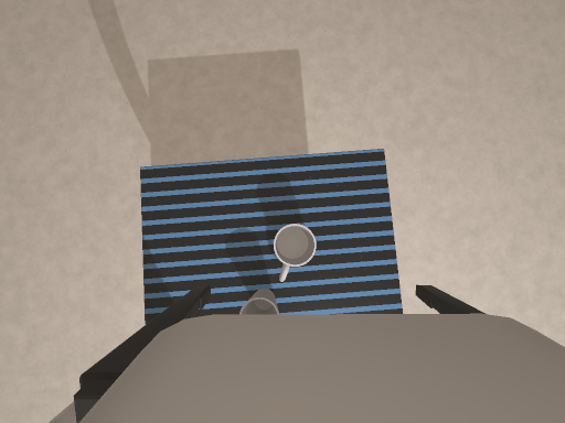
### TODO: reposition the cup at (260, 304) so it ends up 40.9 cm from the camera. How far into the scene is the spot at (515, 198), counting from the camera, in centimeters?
121.3

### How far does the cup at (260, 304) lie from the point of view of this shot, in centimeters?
51.5

